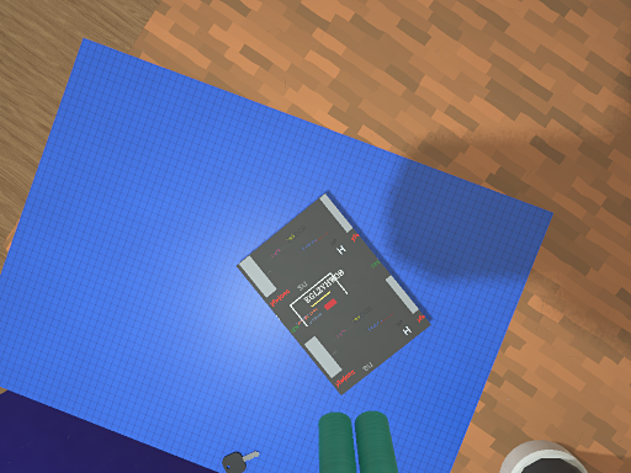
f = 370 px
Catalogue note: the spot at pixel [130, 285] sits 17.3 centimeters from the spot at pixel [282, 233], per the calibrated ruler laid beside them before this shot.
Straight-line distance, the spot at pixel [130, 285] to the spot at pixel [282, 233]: 17.3 centimeters.
